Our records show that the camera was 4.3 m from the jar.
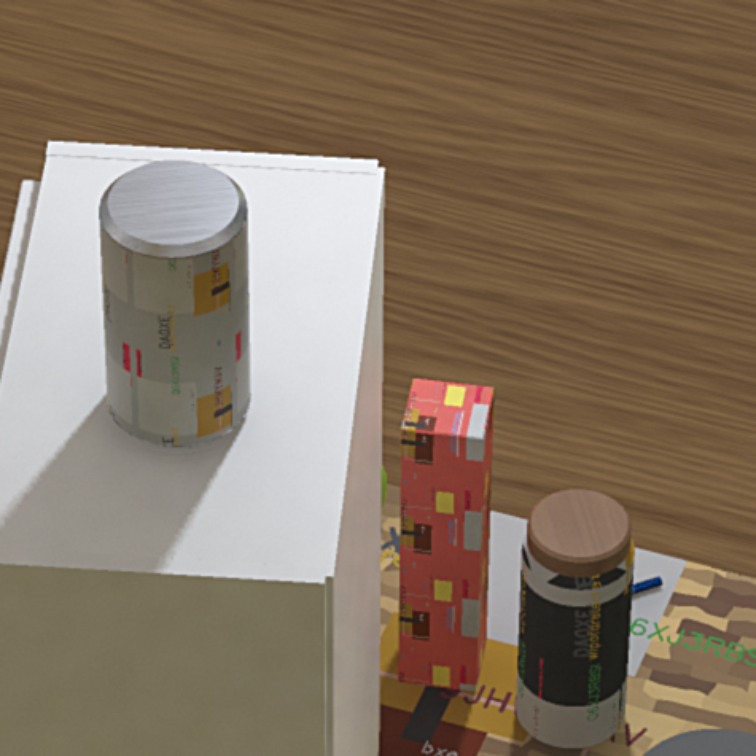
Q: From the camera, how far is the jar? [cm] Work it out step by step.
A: Depth = 430.0 cm (given)
So the depth is 430.0 cm.
